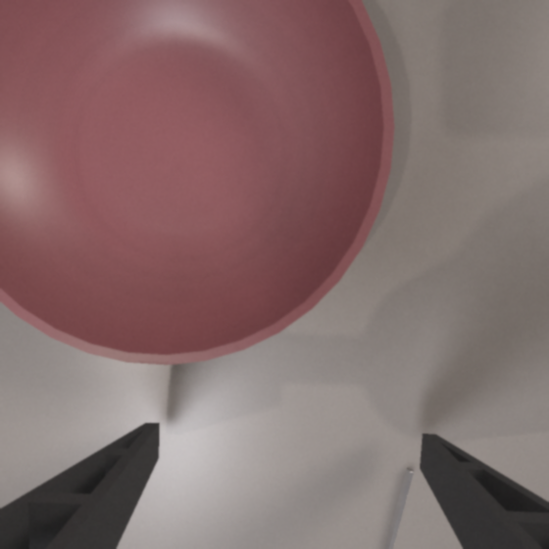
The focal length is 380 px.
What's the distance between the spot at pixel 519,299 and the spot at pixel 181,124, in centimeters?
14cm
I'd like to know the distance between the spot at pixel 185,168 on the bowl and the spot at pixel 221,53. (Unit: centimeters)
4.1cm
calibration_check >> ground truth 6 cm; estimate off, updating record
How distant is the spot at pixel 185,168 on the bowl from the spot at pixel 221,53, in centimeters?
6cm
